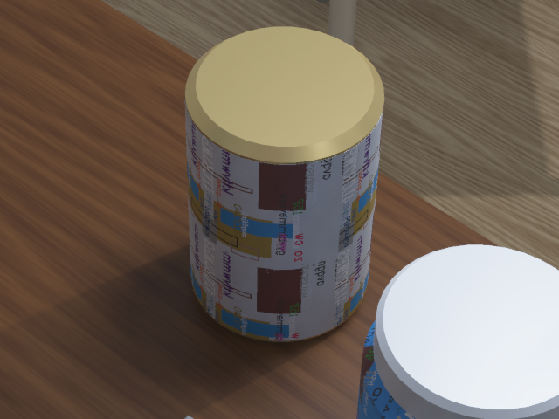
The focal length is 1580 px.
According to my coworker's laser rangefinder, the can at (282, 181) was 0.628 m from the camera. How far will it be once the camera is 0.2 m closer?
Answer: 0.428 m
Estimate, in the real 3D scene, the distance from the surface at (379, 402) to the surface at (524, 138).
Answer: approximately 1.681 m
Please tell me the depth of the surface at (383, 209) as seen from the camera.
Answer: approximately 0.766 m
